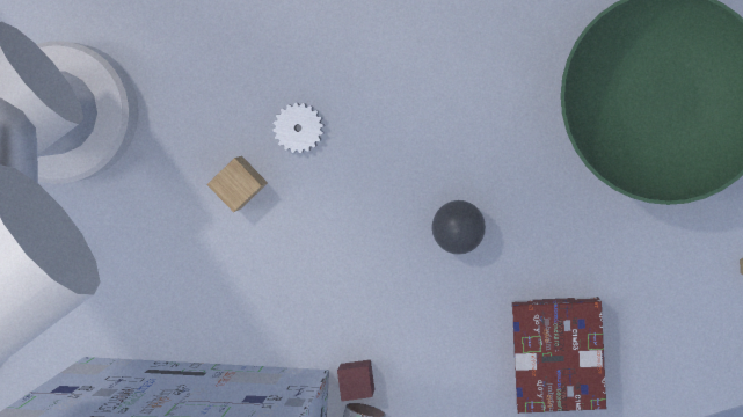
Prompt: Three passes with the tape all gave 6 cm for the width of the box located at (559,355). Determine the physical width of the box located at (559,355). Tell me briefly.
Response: 6 cm wide.

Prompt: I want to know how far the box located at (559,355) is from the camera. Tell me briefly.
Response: 80 cm.

